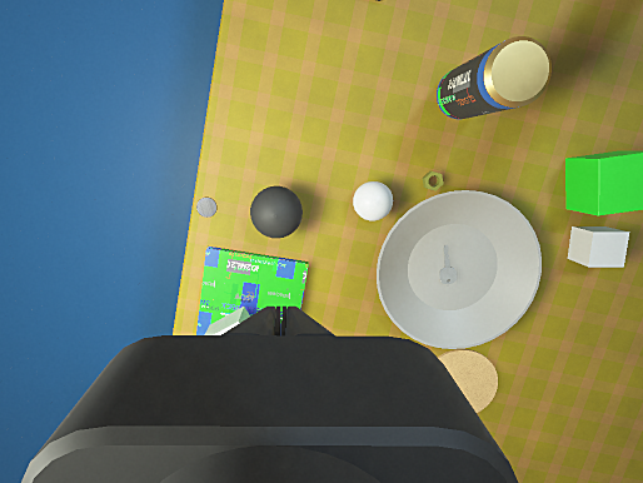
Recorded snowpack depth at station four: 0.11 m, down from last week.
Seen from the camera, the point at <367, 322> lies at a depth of 0.53 m.
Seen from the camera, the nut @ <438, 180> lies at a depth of 0.5 m.
